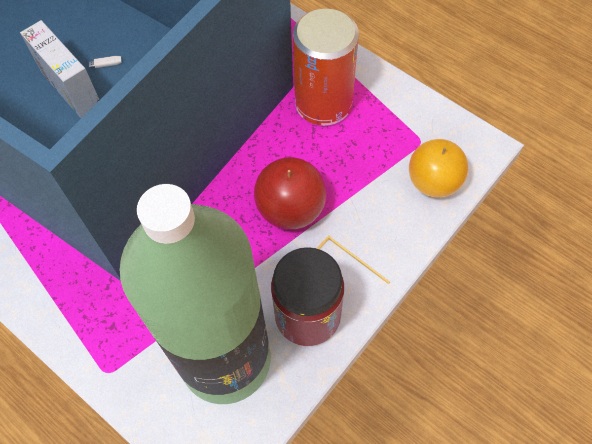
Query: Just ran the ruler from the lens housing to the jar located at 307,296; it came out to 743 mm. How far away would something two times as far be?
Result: 1486 mm
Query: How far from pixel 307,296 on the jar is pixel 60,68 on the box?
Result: about 477 mm
